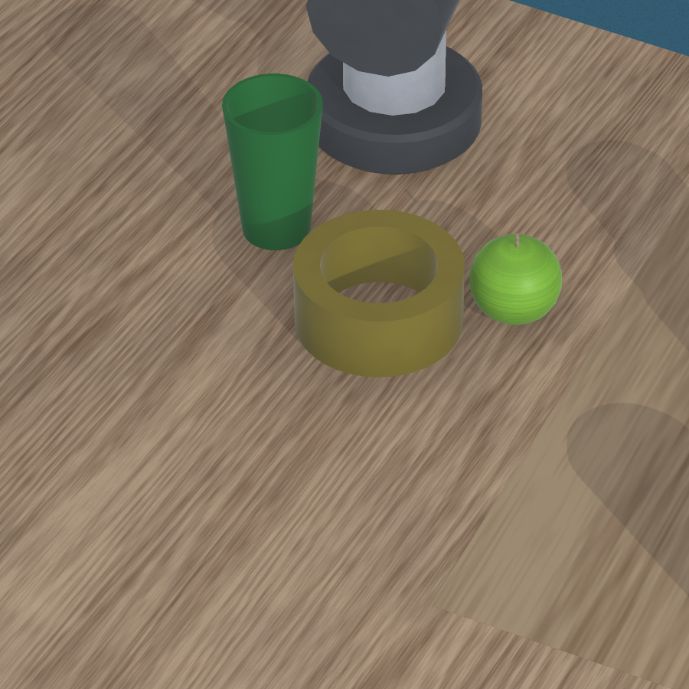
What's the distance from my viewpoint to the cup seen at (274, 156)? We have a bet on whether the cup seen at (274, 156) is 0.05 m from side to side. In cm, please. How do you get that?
Physical span ≈ 5.6 cm
Opposite edges: (231, 161), (316, 161)
Span in pixels = 316 − 231 = 85 px
Focal length ≈ 2930 px
Depth = focal length × physical span / span in pixels = 2930 × 5.6 / 85 = 193.0 cm
